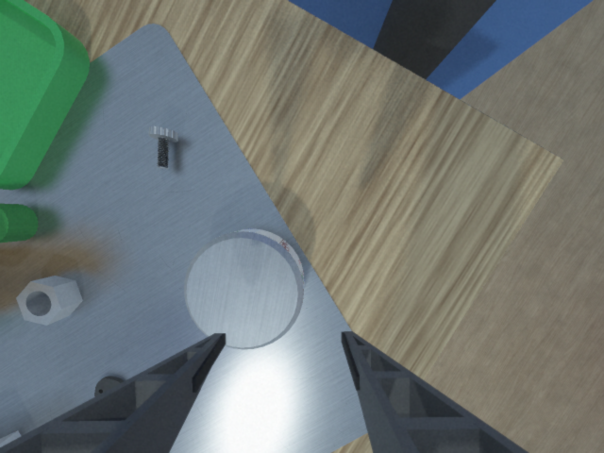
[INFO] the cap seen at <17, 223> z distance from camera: 17 cm
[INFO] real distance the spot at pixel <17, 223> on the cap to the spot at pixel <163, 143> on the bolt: 13 cm
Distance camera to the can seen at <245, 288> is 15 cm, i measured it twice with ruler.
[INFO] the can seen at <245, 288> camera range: 15 cm
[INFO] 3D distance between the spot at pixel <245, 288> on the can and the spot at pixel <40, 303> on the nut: 18 cm
